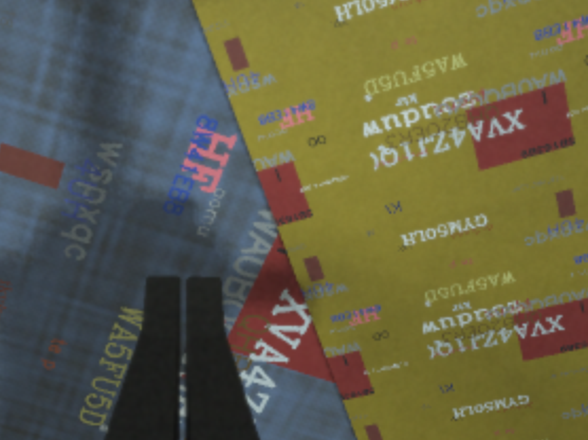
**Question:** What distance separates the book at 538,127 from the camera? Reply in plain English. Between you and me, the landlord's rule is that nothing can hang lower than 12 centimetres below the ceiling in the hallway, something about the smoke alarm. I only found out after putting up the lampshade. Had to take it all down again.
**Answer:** Maybe 18 centimetres.

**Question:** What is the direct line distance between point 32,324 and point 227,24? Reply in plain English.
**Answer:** approx 12 centimetres

